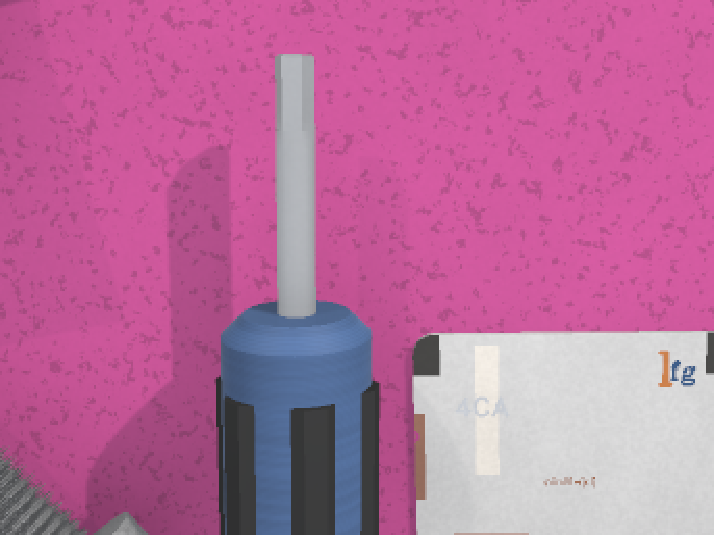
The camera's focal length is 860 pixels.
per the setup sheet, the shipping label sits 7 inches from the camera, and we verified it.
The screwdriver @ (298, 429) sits 4 inches from the camera.
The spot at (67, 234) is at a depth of 5 inches.
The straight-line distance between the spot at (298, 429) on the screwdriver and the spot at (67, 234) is 2 inches.
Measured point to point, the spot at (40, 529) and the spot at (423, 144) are 3 inches apart.
